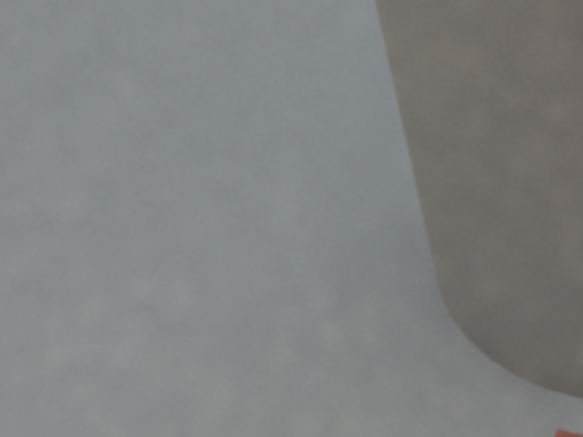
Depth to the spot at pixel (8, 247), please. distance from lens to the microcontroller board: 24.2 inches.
25.4 inches.
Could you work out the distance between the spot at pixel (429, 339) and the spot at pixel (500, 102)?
2.7 inches.
